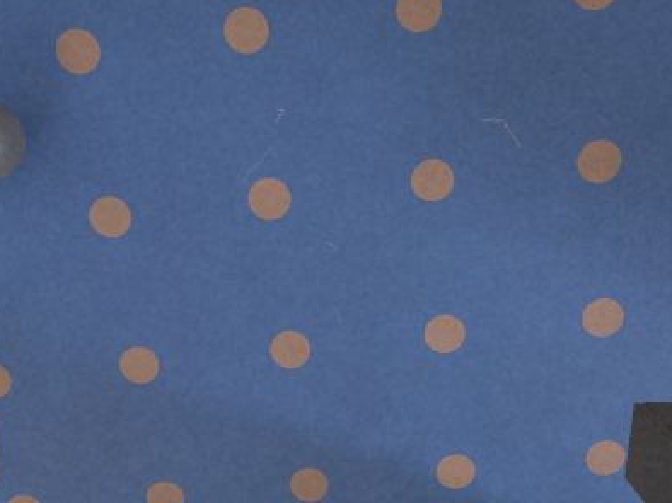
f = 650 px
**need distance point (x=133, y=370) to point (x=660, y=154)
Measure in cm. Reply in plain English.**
It's about 19.8 cm.

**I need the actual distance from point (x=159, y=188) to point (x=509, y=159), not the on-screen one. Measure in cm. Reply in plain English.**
Around 11.9 cm.

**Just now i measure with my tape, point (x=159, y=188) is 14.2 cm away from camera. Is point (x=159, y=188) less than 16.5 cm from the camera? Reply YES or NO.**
YES

